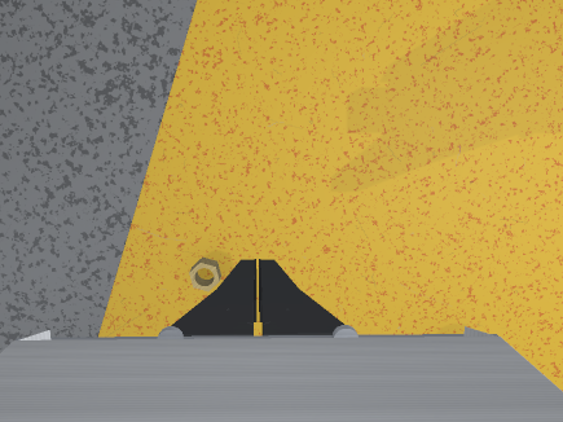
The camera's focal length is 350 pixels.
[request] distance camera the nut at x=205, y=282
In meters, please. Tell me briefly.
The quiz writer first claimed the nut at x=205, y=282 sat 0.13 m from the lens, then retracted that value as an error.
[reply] Maybe 0.168 m.
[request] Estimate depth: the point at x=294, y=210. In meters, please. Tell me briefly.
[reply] Somewhere near 0.164 m.
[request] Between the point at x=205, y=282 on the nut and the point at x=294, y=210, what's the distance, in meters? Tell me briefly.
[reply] 0.055 m or so.
